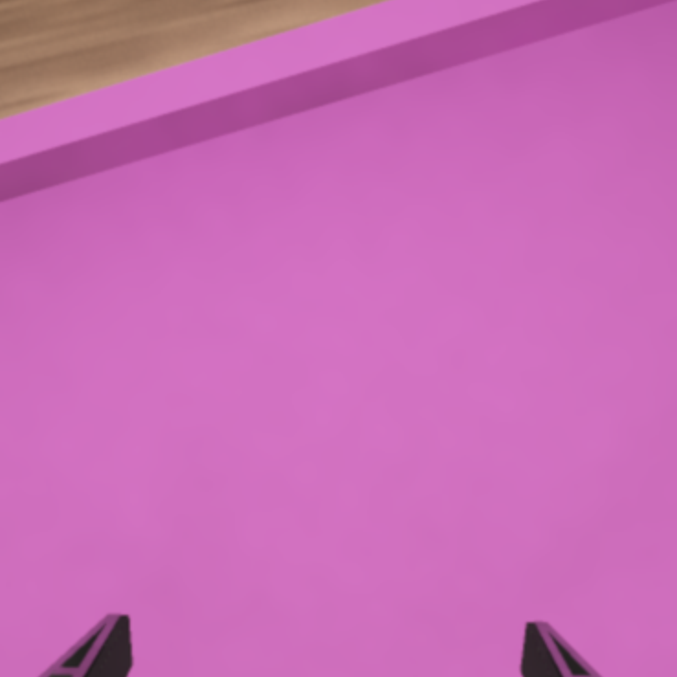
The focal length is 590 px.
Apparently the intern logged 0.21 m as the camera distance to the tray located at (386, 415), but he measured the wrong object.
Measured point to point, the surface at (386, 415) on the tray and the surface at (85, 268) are 0.077 m apart.
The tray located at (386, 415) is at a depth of 0.142 m.
